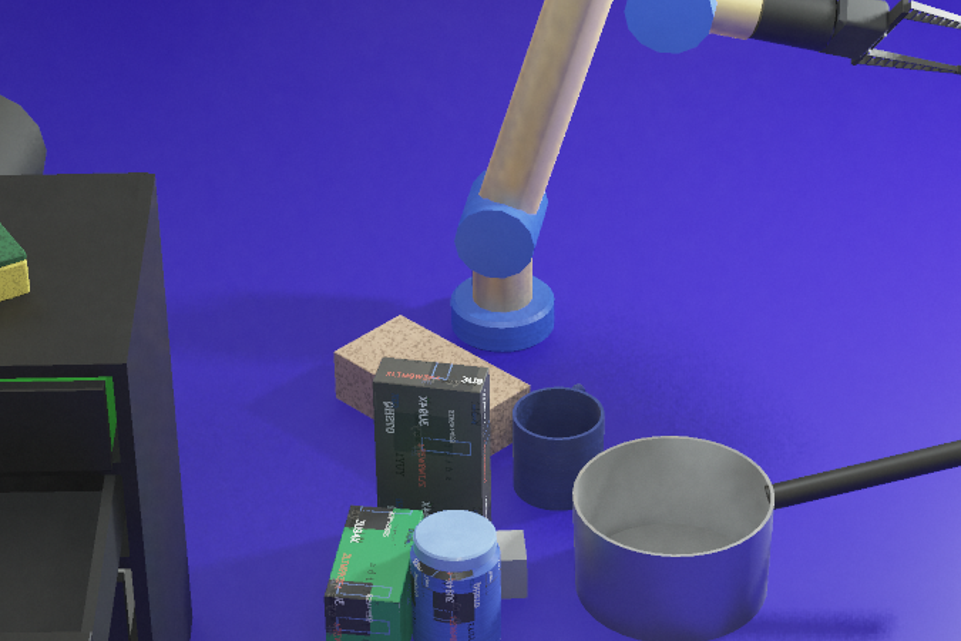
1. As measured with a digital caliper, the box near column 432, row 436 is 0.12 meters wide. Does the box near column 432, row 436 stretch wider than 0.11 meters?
yes
